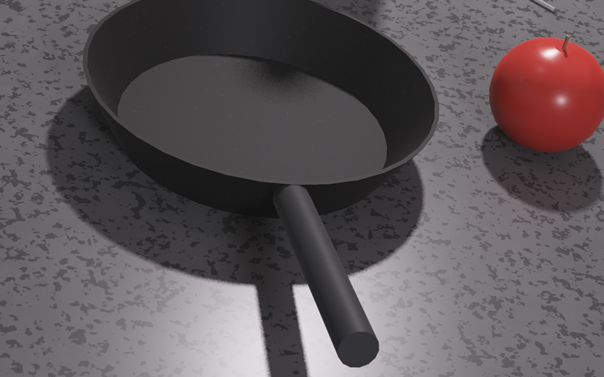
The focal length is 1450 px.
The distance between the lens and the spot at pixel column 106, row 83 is 97 centimetres.
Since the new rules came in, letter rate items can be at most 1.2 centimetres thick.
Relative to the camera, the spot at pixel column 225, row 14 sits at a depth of 105.5 centimetres.
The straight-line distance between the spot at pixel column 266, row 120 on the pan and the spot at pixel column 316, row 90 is 6.1 centimetres.
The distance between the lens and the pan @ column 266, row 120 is 99.8 centimetres.
